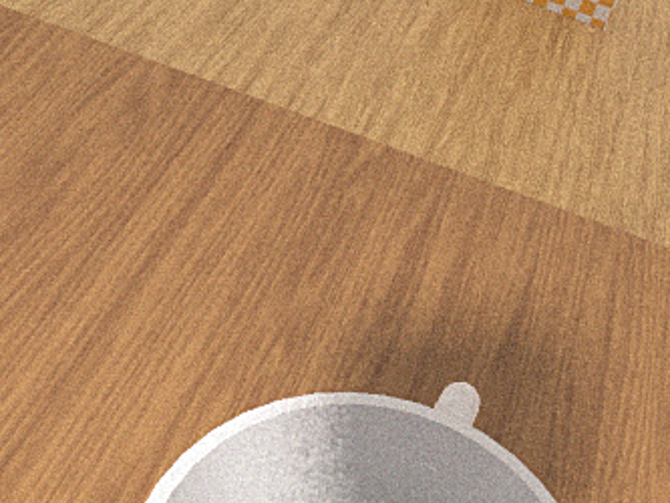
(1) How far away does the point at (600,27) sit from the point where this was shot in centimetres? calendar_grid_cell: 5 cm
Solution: about 208 cm
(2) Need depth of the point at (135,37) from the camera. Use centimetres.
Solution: about 172 cm
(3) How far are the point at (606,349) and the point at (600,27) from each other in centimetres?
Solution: about 185 cm
